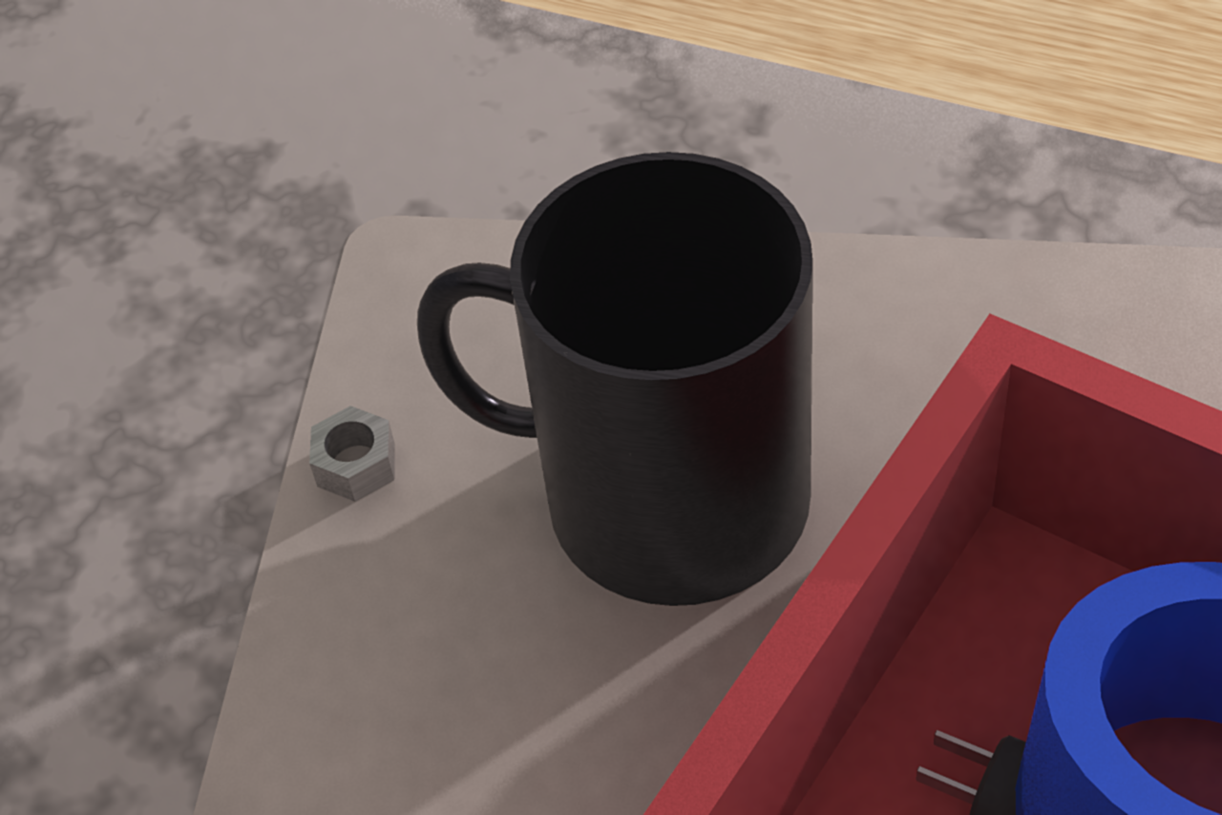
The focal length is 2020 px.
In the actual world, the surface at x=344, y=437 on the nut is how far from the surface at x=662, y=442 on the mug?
15 cm

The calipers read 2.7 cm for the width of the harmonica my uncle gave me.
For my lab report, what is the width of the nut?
2.8 cm

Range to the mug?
56 cm

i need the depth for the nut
67 cm

